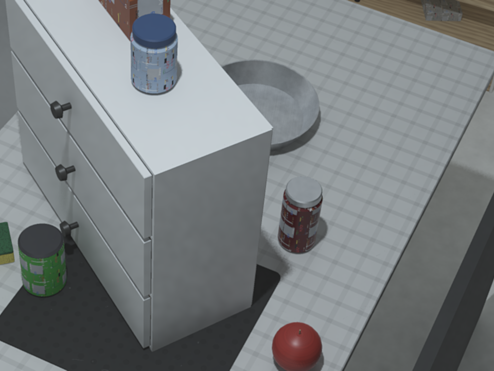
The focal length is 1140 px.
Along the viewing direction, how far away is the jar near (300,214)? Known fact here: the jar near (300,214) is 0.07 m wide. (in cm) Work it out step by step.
Actual size = 7.0 cm, as given
Edges: (281, 211), (319, 217)
Size in the image = √((319 - 281)² + (217 - 211)²) = 38 px
Distance from the camera = focal length · actual size / size in the image = 1140 · 7.0 / 38 = 210.0 cm
